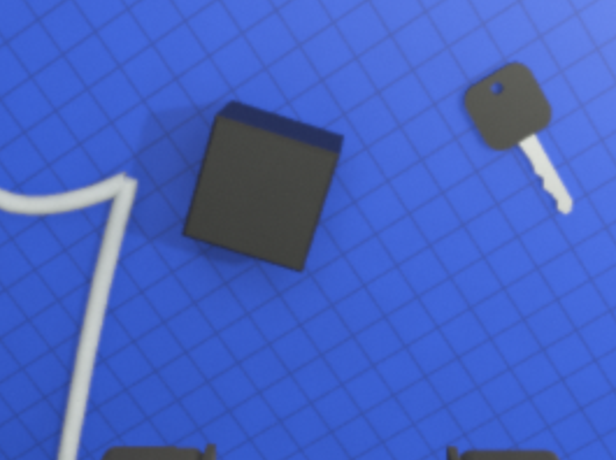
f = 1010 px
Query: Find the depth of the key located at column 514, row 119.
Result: 13.8 inches
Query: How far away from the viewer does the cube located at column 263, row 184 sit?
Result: 12.8 inches
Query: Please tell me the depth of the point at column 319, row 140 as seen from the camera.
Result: 13.2 inches
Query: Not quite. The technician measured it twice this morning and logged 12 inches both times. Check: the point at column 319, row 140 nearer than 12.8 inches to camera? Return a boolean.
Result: True
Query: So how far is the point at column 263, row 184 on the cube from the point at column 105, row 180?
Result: 2.7 inches
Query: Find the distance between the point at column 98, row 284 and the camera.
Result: 13.4 inches
